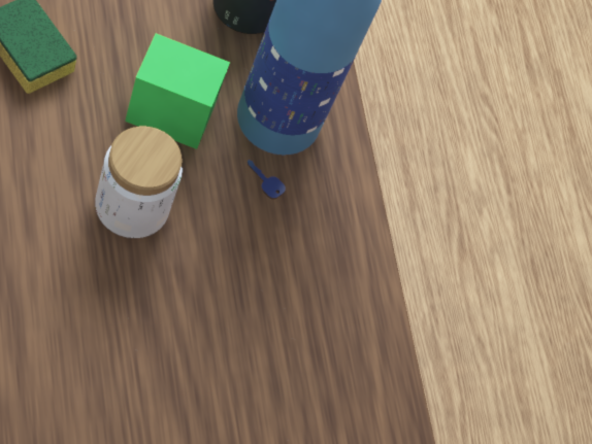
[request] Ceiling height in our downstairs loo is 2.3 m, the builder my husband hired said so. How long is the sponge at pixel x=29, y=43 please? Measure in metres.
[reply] About 0.1 m.
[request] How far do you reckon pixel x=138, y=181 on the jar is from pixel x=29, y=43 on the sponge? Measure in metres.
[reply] About 0.2 m.
